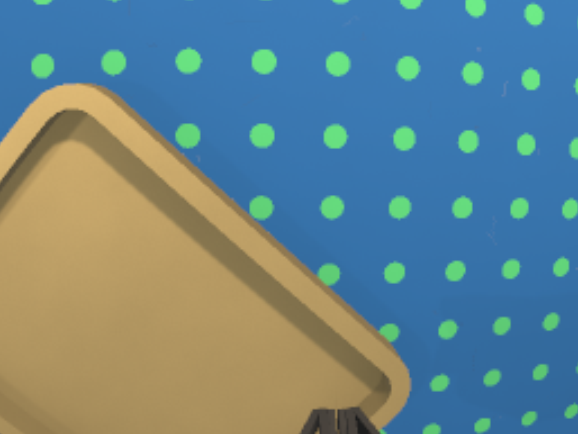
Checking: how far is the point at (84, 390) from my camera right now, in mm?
I'd estimate 174 mm.
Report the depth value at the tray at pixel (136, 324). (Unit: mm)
The depth is 171 mm.
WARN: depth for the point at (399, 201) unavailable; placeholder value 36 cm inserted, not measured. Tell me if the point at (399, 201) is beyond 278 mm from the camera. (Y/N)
N
